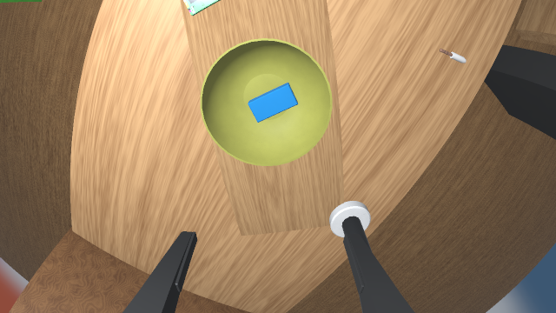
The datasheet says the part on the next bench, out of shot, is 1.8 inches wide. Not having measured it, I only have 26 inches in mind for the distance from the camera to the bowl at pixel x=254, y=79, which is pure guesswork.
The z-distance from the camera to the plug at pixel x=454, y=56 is 14.2 inches.
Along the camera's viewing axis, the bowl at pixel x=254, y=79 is 15.7 inches out.
